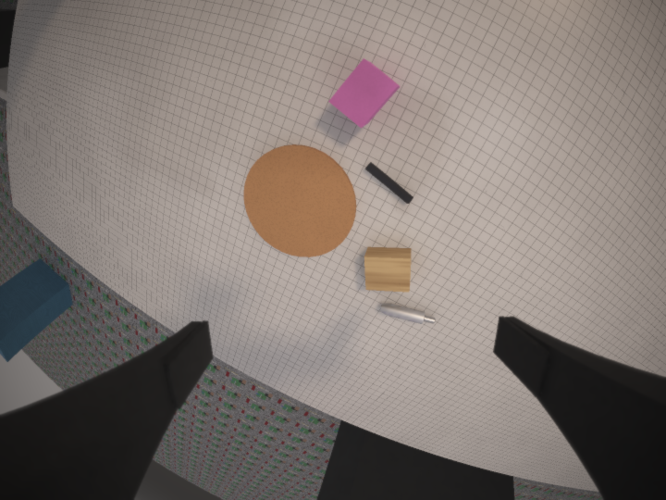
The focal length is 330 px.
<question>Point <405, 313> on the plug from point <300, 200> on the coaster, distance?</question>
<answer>I'd say 129 millimeters.</answer>
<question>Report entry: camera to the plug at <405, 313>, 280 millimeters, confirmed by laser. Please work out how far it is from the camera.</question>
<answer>You said it's 280 millimeters.</answer>
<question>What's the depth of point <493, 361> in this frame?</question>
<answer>Depth: 294 millimeters.</answer>
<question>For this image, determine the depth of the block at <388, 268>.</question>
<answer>The depth is 256 millimeters.</answer>
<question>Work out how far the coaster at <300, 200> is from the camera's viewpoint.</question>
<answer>That's 262 millimeters.</answer>
